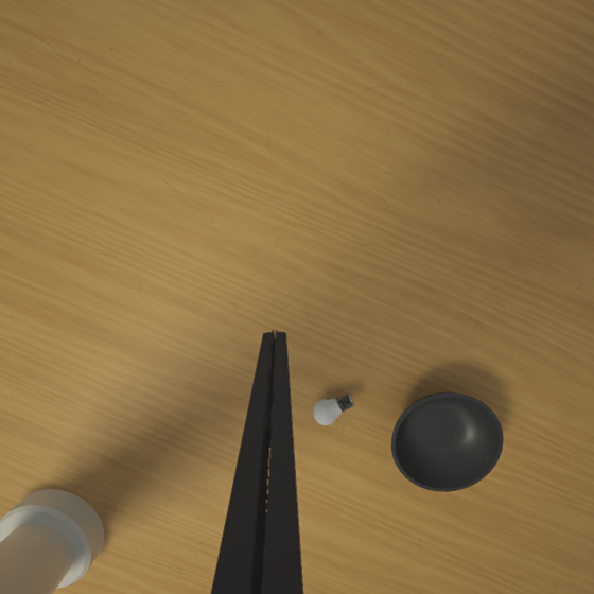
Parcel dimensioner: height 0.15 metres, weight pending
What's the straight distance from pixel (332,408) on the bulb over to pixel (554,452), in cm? About 19.7 centimeters.
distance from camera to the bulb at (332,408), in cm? About 22.8 centimeters.
